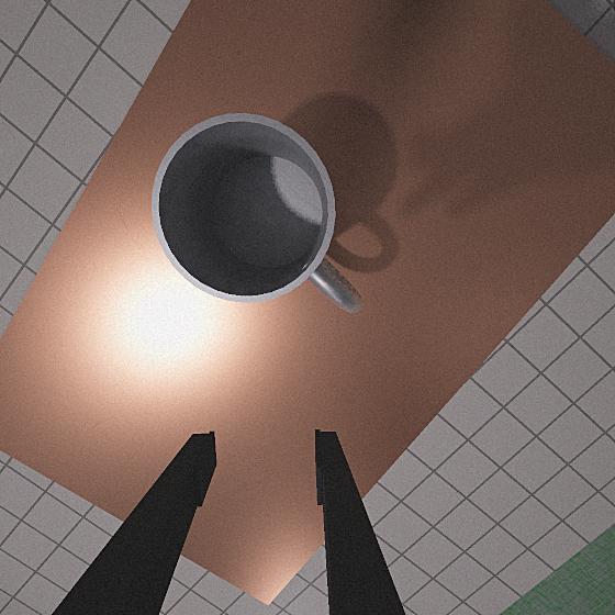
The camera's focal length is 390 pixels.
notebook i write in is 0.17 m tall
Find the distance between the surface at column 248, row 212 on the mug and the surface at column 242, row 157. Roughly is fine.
roughly 0.03 m
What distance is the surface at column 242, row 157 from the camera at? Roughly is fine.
roughly 0.24 m
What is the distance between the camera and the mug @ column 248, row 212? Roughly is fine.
roughly 0.26 m
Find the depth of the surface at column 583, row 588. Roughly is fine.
roughly 1.11 m
